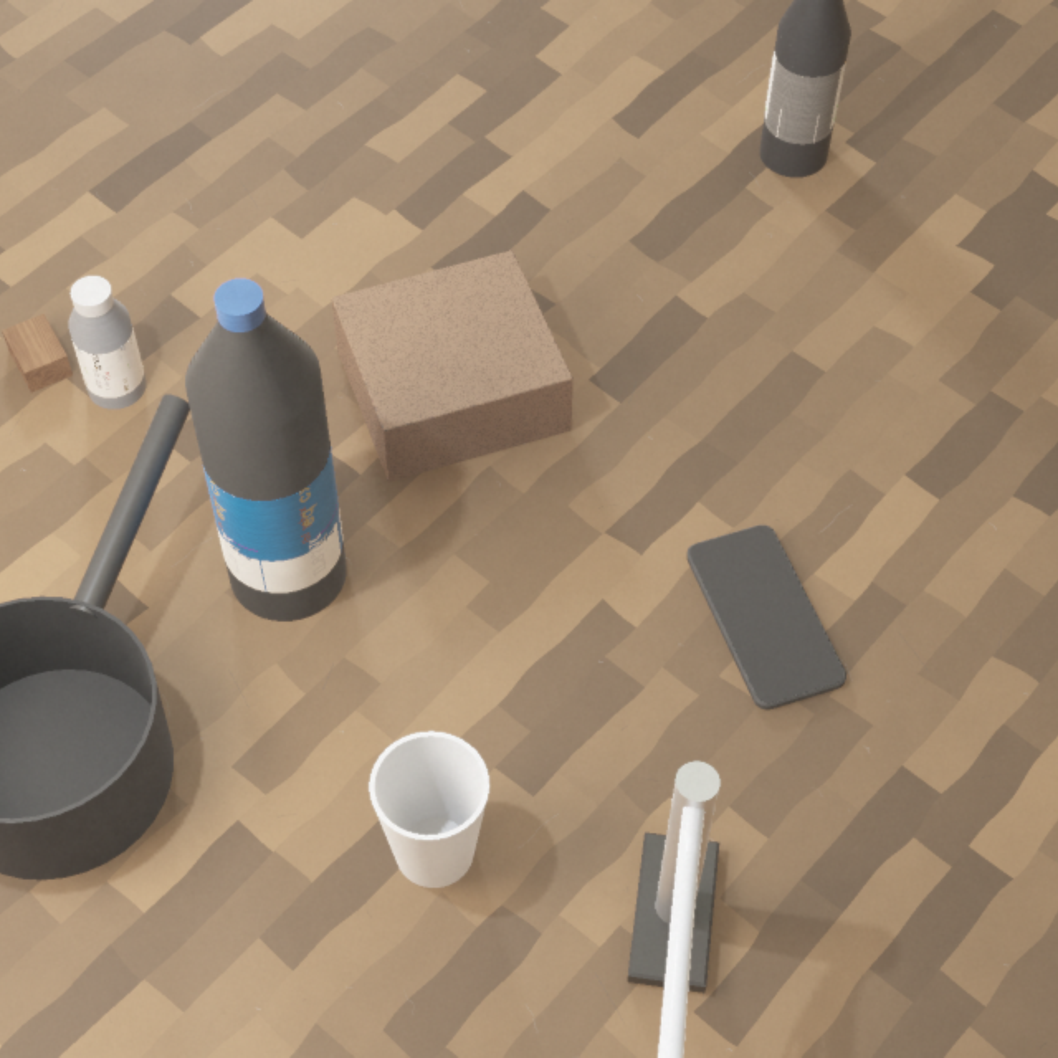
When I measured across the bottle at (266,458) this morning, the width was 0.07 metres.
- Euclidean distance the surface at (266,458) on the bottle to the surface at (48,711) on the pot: 0.23 metres
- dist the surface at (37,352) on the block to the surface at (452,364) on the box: 0.28 metres
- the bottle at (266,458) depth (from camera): 1.01 metres
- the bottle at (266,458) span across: 0.07 metres
